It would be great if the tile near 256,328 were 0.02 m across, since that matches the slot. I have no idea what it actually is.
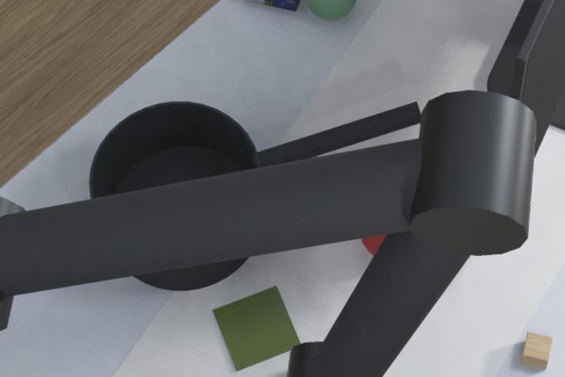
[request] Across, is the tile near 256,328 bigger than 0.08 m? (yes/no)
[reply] No
